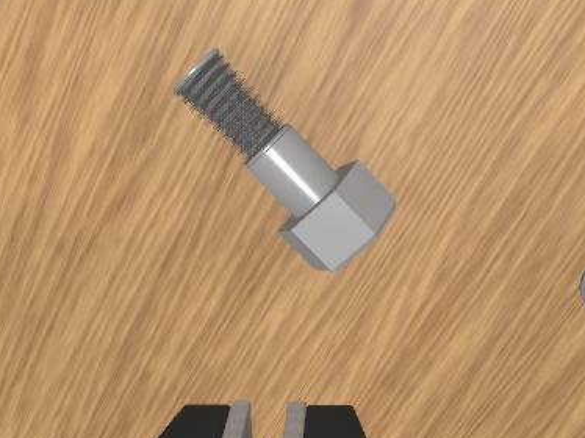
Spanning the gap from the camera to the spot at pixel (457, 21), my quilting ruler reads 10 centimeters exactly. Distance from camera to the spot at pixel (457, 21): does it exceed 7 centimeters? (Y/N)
Y.

